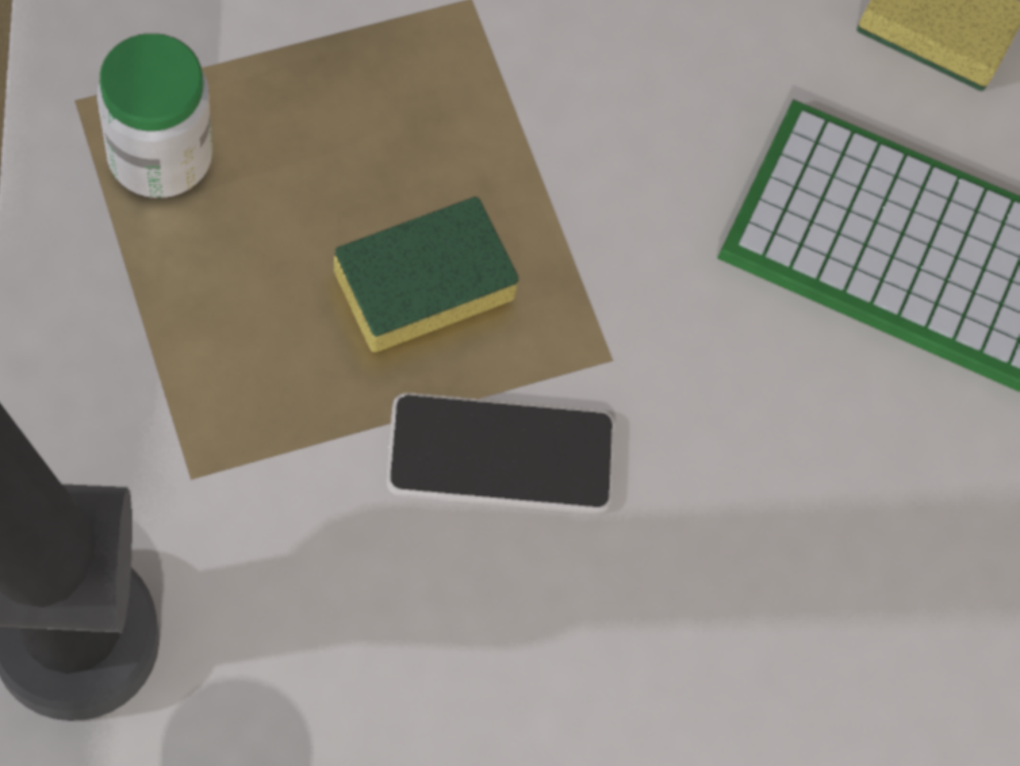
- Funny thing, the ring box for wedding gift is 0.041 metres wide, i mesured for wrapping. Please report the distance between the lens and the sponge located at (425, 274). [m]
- 1.3 metres.
